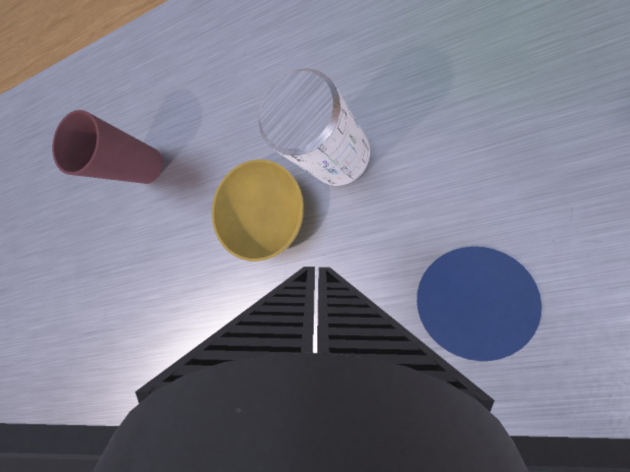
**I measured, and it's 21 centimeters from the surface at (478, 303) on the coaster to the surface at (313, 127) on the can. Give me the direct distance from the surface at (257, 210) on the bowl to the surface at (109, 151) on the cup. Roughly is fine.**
17 centimeters.

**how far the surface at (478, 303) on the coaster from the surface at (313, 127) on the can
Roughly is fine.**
21 centimeters.

